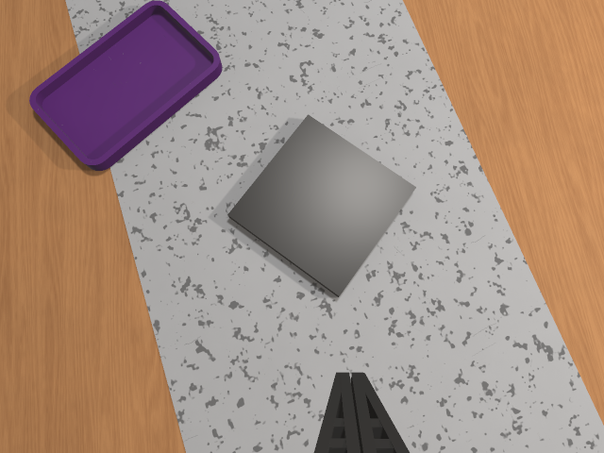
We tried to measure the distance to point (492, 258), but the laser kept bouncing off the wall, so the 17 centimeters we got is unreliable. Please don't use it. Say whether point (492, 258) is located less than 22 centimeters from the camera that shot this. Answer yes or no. No.
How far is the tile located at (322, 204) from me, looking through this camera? 35 centimeters.
